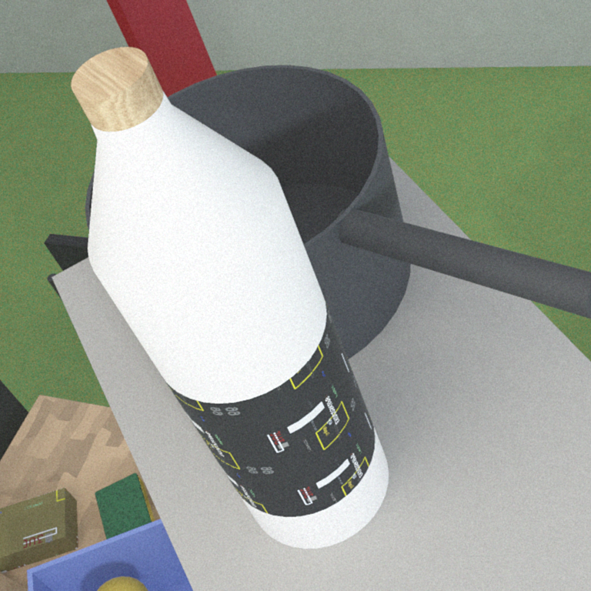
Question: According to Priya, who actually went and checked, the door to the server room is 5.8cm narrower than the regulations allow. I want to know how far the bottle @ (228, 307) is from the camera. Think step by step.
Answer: Real size ≈ 8.5 cm
Edges: (143, 347), (303, 244)
Apparent size = √((303 − 143)² + (347 − 244)²) = 190 px
Focal length ≈ 950 px
Distance = focal length × real size ÷ apparent size = 950 × 8.5 ÷ 190 = 42.5 cm
